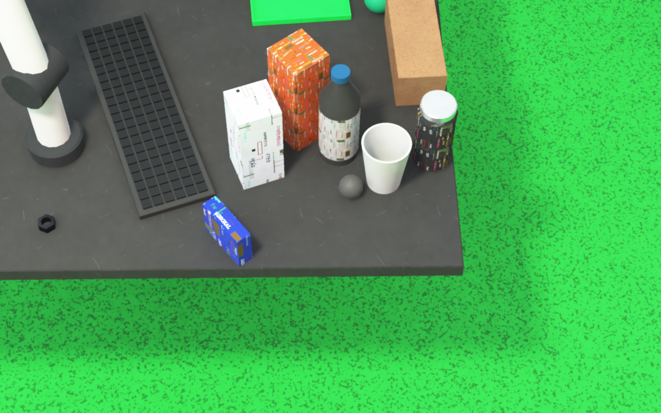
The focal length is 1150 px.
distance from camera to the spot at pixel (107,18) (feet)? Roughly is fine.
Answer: 7 ft
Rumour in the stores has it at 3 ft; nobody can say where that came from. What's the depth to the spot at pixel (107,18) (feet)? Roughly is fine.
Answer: 7 ft
